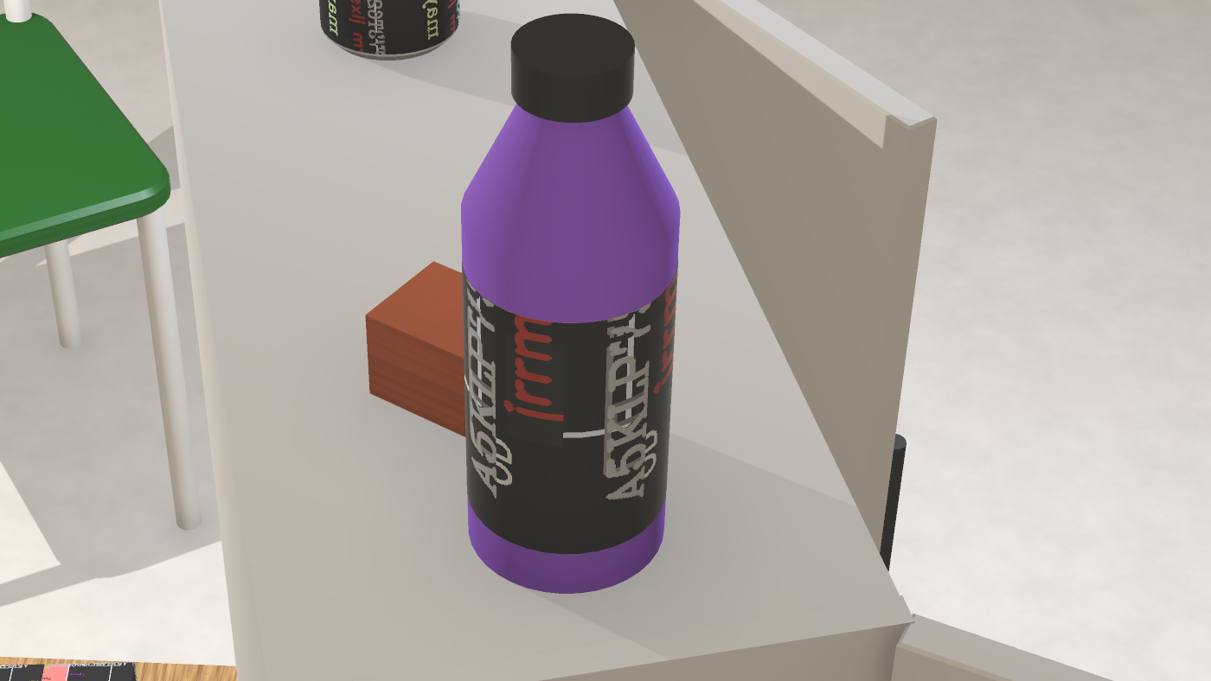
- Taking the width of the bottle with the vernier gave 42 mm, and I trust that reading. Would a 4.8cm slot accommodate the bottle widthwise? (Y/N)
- Y
